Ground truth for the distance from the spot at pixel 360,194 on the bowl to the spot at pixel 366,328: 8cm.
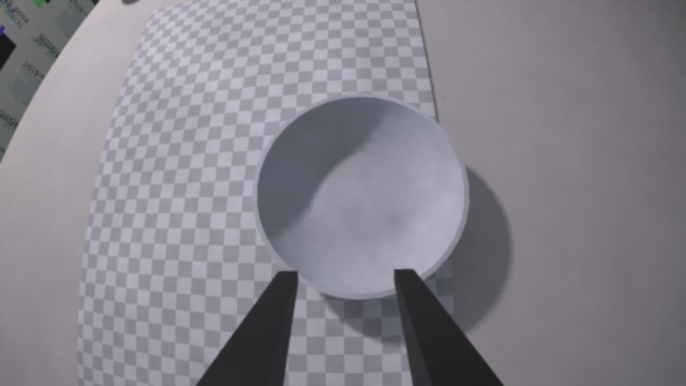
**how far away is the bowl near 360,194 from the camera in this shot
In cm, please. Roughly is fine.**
Roughly 21cm

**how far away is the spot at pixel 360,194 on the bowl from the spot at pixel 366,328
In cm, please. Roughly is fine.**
8cm

